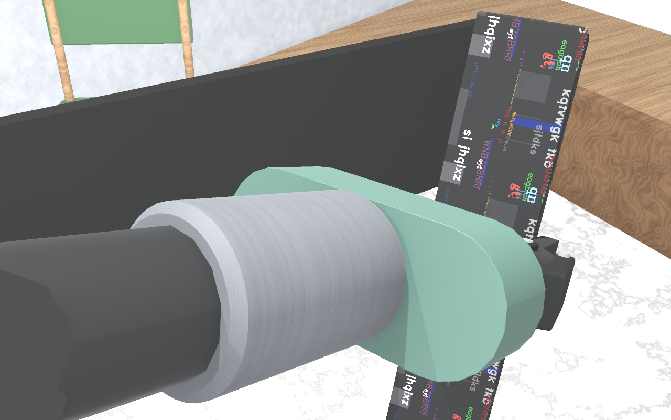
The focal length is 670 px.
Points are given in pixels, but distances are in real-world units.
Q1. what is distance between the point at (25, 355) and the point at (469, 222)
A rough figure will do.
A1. In the real scene, the point at (25, 355) and the point at (469, 222) are separated by 14 cm, point to point.

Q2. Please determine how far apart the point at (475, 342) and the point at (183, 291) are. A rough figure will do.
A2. As the crow flies, the point at (475, 342) to the point at (183, 291) is 9 cm.

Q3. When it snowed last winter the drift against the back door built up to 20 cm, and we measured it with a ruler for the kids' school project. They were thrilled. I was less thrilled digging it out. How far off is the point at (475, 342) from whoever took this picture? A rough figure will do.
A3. The distance between the lens and the point at (475, 342) is 20 cm.

